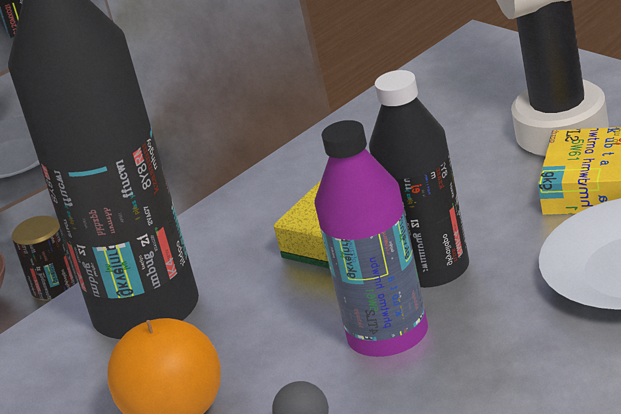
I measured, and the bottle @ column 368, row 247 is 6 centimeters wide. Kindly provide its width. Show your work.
Actual size ≈ 6.0 cm (from the question)
There's nothing to calculate: the width is 6.0 cm.
